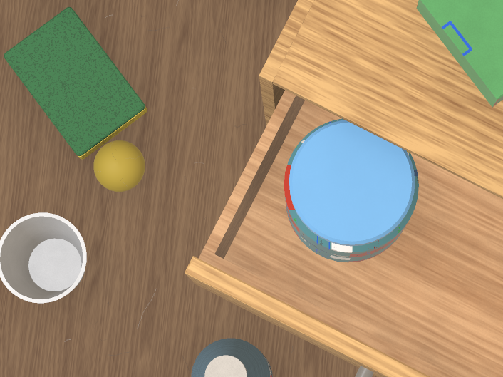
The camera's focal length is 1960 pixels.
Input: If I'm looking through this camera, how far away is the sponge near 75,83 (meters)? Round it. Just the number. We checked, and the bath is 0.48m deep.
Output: 1.6
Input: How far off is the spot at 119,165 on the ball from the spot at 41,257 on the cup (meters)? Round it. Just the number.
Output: 0.1
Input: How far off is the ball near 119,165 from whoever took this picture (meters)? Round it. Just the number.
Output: 1.6
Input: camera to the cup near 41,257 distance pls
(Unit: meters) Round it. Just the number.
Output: 1.6
